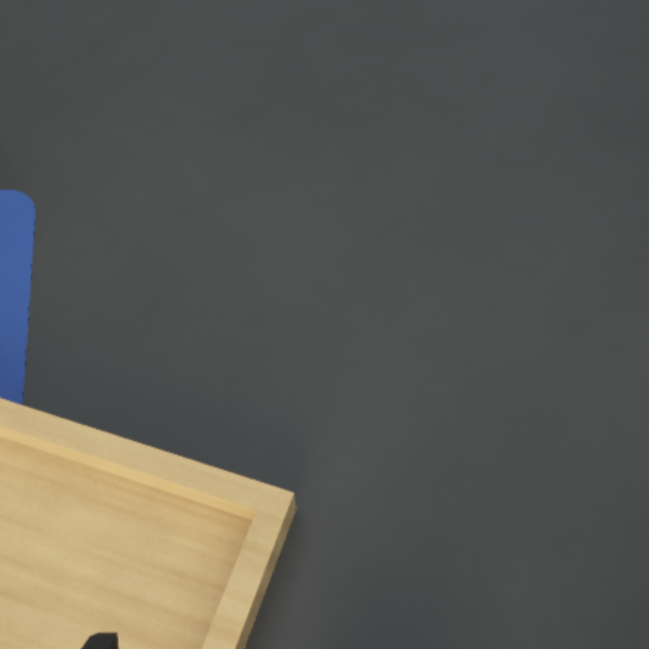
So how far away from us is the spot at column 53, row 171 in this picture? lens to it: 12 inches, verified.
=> 12 inches
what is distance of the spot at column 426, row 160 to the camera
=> ~12 inches
